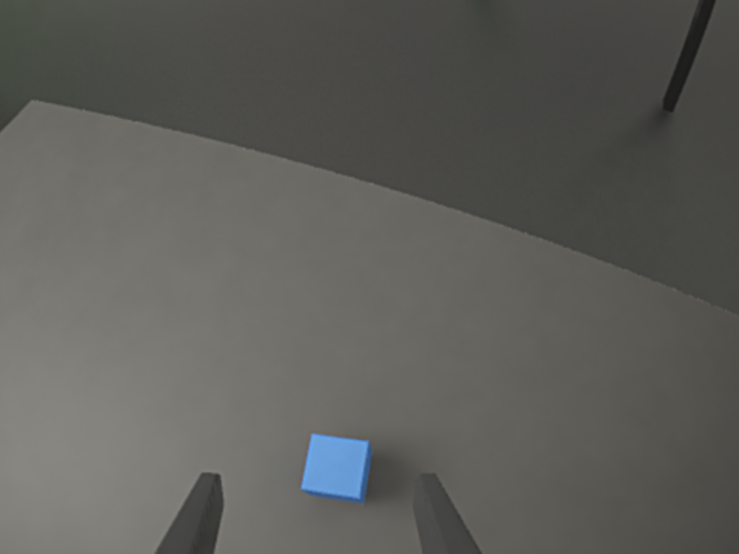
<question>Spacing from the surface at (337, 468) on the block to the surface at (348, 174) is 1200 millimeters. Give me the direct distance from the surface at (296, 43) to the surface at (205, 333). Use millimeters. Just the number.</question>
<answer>1741</answer>
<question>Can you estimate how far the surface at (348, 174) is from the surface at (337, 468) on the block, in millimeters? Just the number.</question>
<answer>1200</answer>
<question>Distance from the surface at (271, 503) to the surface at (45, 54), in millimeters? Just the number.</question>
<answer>2819</answer>
